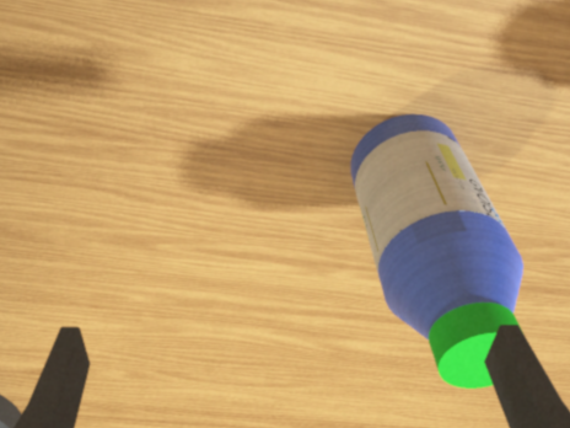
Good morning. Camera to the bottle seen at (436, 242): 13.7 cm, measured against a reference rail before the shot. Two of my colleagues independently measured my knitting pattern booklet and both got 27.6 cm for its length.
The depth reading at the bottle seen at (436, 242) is 13.7 cm.
